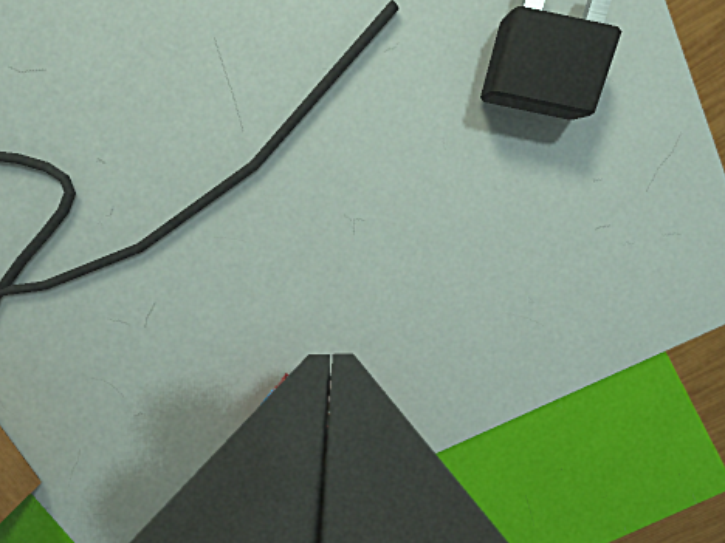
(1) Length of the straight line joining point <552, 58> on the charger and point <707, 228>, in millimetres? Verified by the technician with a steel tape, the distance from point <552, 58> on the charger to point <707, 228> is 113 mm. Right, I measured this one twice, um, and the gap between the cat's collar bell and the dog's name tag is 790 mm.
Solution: It's 113 mm.
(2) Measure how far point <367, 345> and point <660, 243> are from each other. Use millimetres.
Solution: I get 147 mm.
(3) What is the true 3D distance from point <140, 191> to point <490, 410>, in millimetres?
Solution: 209 mm
